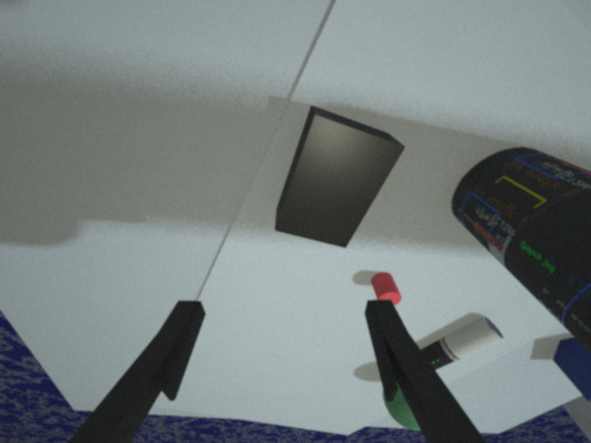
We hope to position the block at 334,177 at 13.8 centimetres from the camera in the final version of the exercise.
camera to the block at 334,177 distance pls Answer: 11.8 centimetres or so.
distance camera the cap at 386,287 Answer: About 17.8 centimetres.
